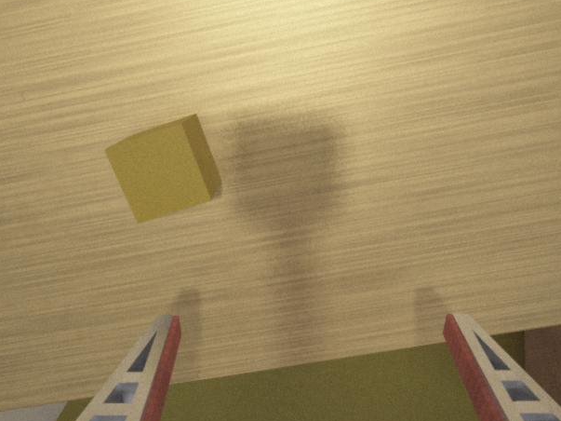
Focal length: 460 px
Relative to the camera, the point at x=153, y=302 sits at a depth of 0.186 m.
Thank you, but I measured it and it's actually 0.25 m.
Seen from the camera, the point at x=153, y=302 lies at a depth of 0.25 m.
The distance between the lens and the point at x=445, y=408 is 1.726 m.
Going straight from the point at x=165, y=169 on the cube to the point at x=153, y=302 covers 0.092 m.
